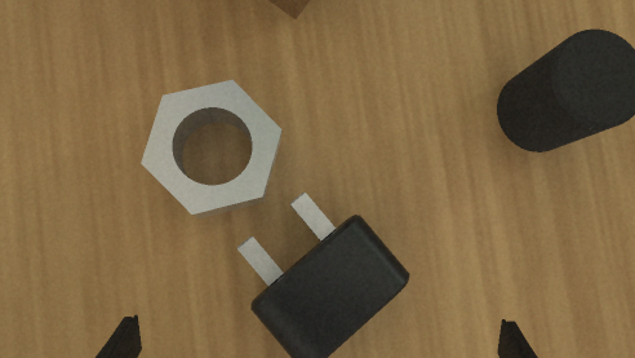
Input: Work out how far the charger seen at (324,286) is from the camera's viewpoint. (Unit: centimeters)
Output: 16.9 centimetres
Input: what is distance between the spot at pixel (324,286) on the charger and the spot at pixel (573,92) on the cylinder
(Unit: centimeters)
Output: 9.4 centimetres
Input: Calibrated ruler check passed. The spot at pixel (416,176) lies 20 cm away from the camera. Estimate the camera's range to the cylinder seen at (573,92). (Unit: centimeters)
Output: 16.3 centimetres
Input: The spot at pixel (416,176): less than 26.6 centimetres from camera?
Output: Yep
